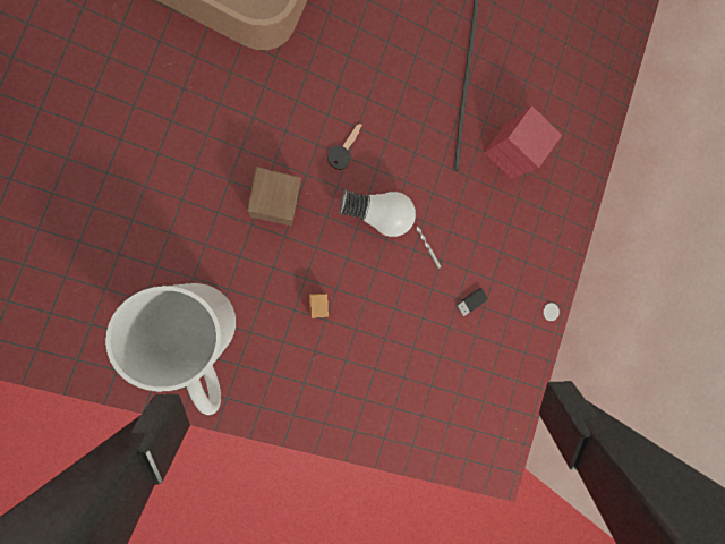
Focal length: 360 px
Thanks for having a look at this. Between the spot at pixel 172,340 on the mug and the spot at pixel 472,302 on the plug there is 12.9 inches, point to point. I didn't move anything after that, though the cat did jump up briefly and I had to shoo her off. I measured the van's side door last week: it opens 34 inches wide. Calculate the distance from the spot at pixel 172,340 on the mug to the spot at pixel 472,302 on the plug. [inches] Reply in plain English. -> Straight-line distance, the spot at pixel 172,340 on the mug to the spot at pixel 472,302 on the plug: 12.9 inches.
